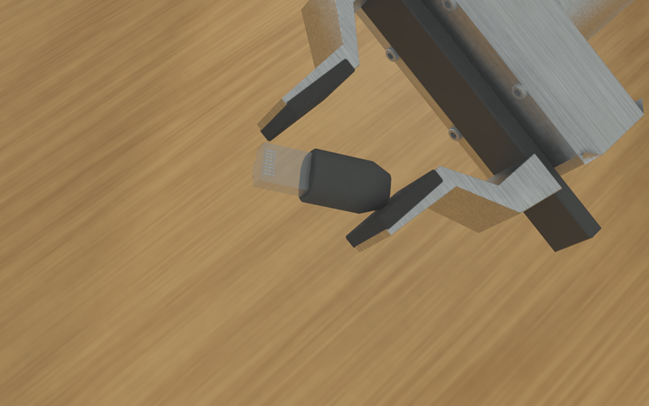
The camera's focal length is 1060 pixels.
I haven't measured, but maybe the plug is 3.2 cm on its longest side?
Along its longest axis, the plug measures 4.1 cm.
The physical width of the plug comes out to 1.6 cm.
